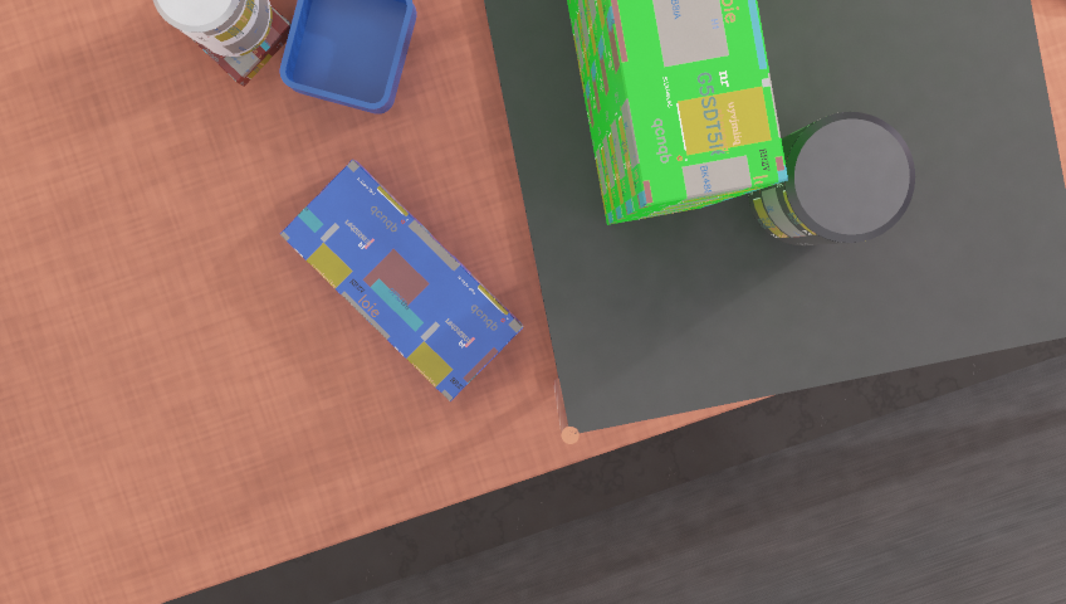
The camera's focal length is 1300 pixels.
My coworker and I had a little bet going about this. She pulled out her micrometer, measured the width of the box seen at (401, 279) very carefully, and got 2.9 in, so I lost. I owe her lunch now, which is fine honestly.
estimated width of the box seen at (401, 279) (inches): 2.9
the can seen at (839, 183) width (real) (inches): 2.1
